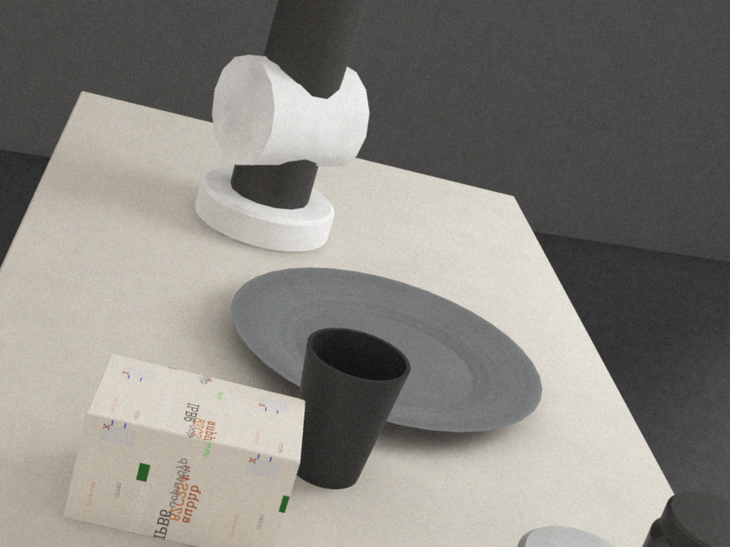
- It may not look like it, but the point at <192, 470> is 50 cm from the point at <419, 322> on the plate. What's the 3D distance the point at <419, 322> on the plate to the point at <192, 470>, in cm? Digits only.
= 50
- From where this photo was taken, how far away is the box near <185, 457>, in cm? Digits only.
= 84
